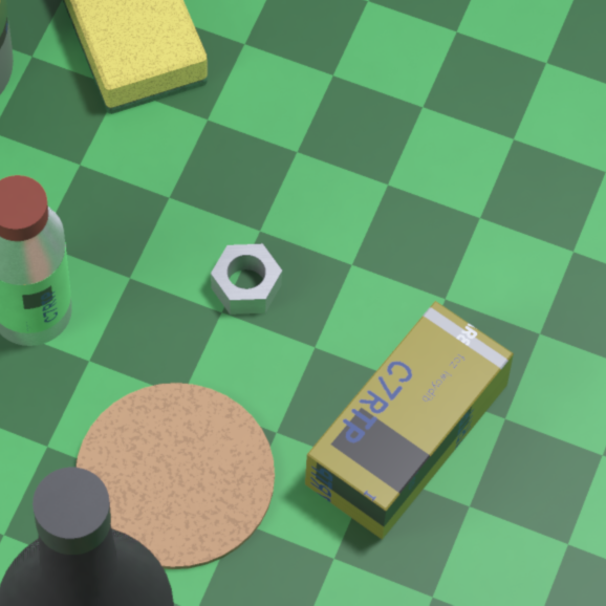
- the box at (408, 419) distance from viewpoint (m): 1.4
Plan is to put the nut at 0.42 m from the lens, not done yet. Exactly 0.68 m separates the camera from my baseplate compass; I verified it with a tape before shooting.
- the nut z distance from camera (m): 1.48
